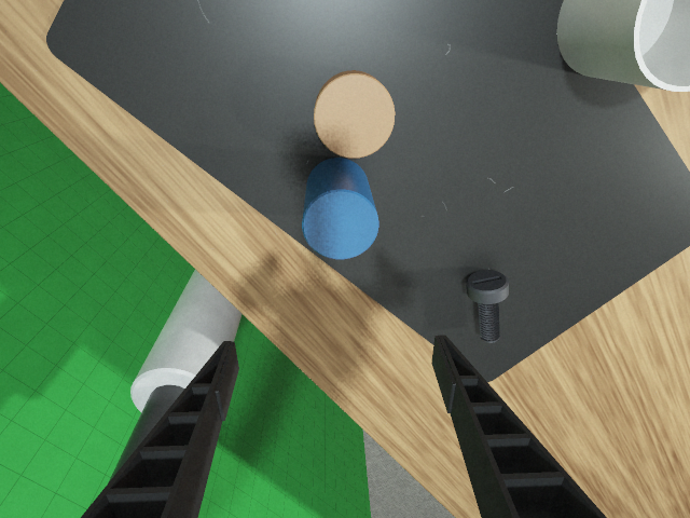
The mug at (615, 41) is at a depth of 23.7 centimeters.
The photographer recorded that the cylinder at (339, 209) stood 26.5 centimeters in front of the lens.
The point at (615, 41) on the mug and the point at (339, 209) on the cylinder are 18.8 centimeters apart.
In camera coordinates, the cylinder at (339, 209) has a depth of 26.5 centimeters.
